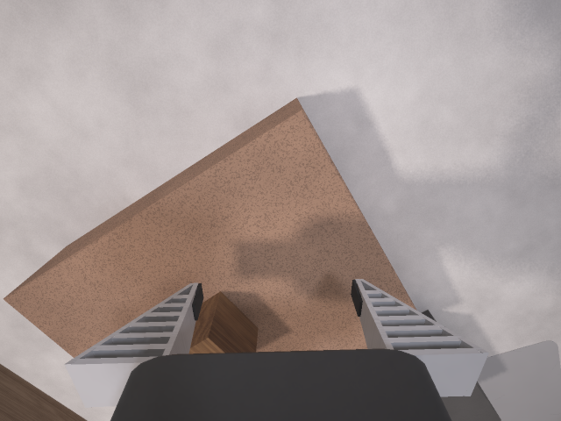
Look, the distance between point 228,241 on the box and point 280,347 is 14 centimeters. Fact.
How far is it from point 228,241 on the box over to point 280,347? 14 centimeters
